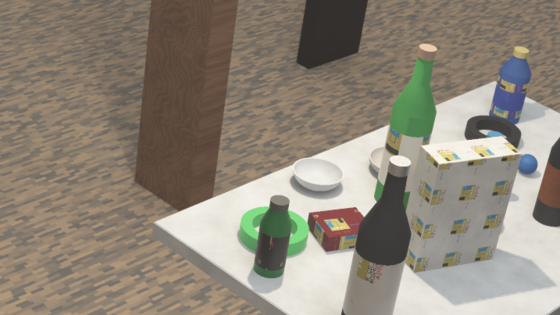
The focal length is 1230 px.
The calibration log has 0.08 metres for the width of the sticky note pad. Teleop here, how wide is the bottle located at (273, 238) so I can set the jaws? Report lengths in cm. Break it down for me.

Distance from the camera: about 191.1 cm
Edges: (259, 234), (289, 239)
Size in the image = sqrt((289 - 259)^2 + (239 - 234)^2) = 30 px
Real size = distance from the camera * size in the image / focal length = 191.1 * 30 / 1230 = 4.7 cm
